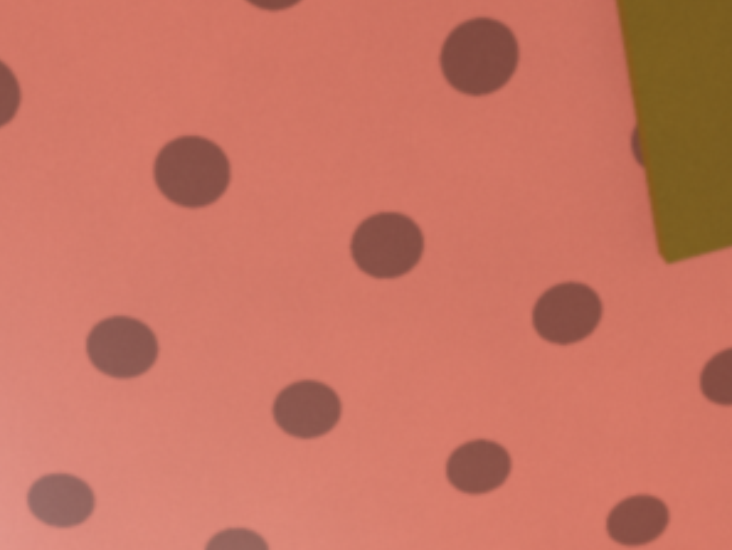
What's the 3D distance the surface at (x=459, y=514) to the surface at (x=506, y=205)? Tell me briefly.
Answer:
Close to 6.4 cm.
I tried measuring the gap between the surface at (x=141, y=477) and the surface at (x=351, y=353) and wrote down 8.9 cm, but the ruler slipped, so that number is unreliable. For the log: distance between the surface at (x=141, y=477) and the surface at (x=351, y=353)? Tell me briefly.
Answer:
Approximately 4.6 cm.
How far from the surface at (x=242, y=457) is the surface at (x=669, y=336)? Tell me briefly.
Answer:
Straight line: 8.1 cm.
